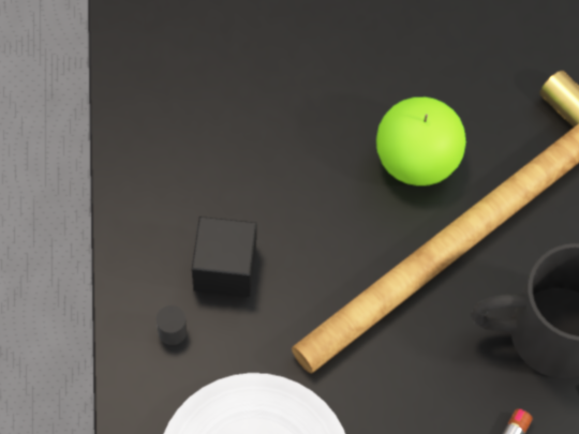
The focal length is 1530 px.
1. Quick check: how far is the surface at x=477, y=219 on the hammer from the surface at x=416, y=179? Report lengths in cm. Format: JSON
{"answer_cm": 5.7}
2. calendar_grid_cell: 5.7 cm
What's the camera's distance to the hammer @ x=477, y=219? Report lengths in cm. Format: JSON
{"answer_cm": 119.7}
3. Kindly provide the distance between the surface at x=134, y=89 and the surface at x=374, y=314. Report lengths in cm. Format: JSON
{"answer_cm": 28.5}
